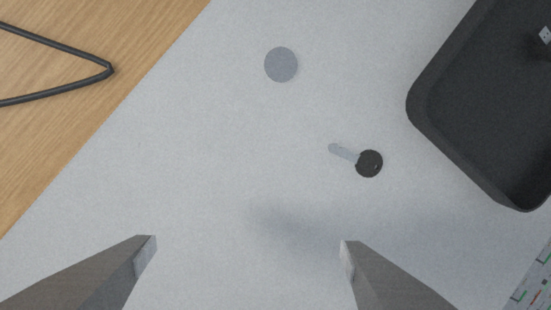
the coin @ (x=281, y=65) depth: 7.3 inches.
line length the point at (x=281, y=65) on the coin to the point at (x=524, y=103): 8.4 inches.
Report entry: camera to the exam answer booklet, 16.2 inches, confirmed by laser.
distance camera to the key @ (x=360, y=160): 8.3 inches.
